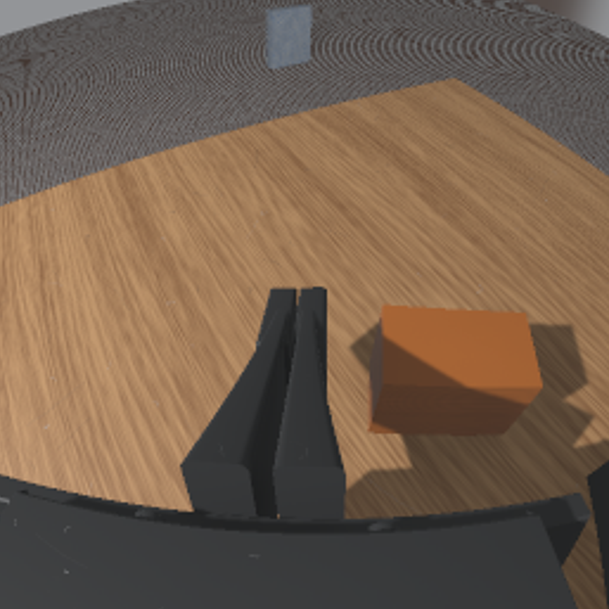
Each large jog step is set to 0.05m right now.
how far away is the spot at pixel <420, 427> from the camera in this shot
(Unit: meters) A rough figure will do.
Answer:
0.15m.
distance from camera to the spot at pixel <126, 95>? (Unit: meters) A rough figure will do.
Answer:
2.16m.
